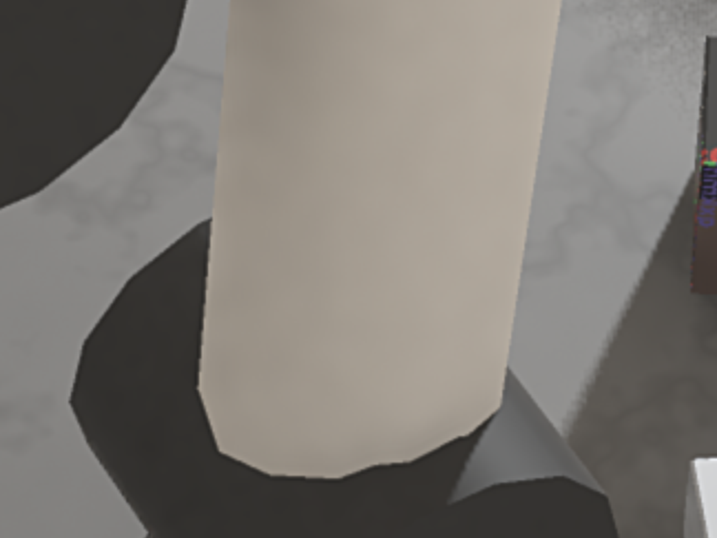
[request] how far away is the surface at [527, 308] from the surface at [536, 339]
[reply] 0.009 metres
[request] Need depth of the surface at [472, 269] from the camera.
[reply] 0.875 metres
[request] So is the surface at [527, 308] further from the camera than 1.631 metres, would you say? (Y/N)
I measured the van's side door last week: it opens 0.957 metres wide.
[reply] N
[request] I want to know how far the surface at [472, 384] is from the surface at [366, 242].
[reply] 0.053 metres
